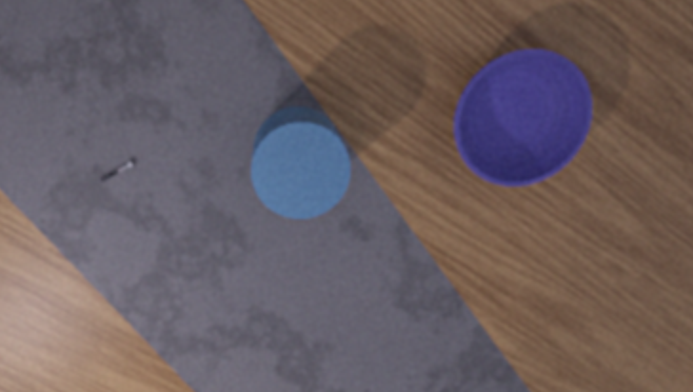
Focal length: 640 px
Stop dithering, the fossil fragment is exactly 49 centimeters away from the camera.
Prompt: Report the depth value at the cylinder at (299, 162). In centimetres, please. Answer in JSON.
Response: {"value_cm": 37.2}

